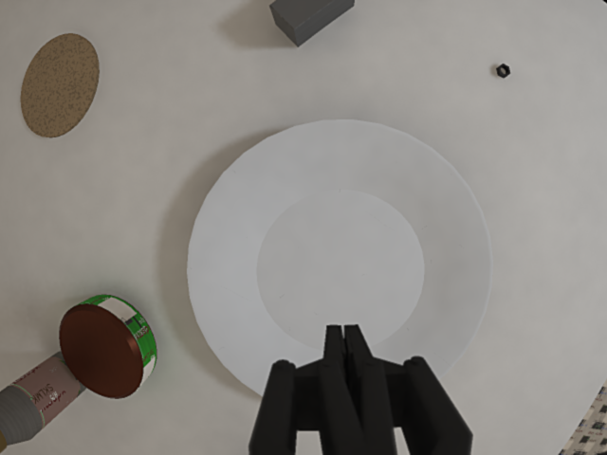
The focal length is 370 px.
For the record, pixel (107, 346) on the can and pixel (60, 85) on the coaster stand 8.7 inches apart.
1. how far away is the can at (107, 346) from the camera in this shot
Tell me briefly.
9.8 inches from the camera.
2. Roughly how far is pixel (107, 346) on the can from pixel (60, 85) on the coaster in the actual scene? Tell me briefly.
8.7 inches
